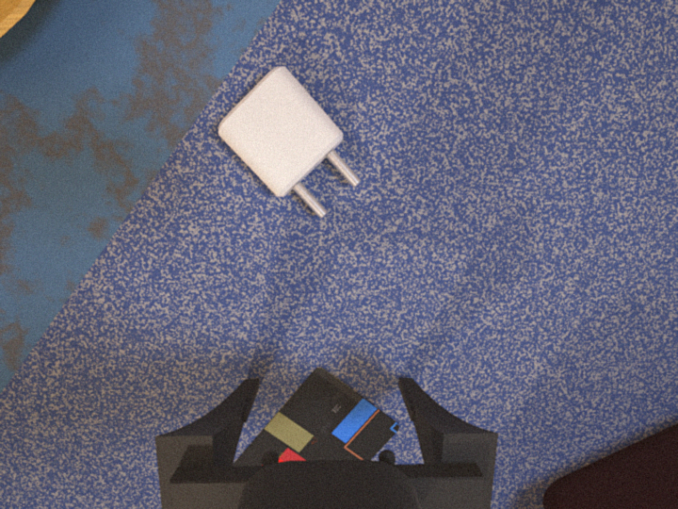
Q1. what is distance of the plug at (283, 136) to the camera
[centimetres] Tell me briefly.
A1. Depth: 12.3 cm.

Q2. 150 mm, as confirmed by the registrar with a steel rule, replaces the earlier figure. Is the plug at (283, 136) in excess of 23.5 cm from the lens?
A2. no

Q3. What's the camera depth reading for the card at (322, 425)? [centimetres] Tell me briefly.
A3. Depth: 19.6 cm.

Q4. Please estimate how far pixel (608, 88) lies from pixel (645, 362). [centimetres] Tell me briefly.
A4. 16.3 cm

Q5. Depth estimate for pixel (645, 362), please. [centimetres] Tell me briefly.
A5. It's 19.8 cm away.

